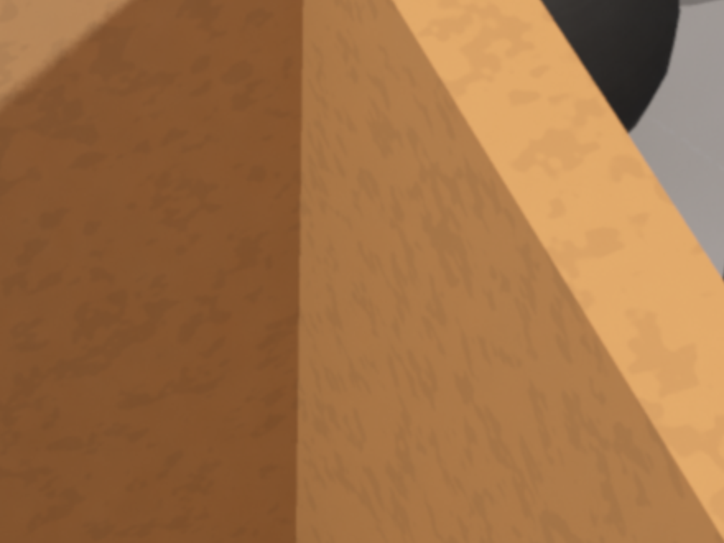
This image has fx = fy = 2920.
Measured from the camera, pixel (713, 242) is 44.6 cm away.
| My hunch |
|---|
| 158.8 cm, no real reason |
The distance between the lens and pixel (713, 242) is 44.6 cm.
